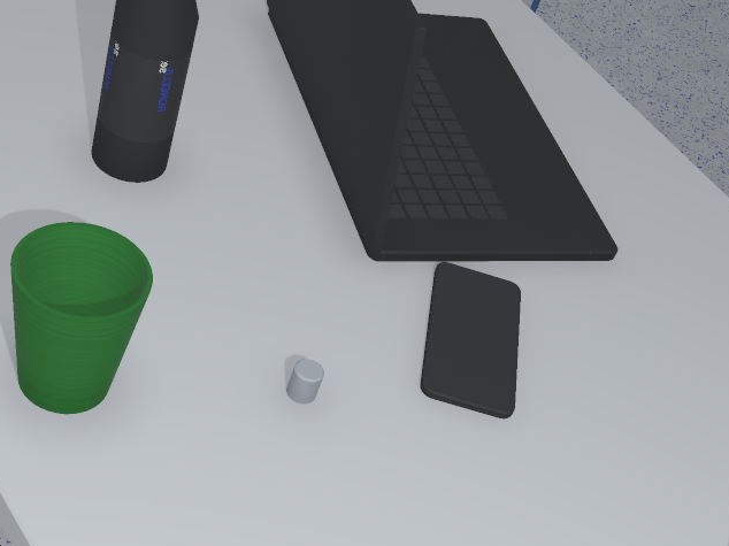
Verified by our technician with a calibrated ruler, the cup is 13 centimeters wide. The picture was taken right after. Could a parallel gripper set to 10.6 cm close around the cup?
no
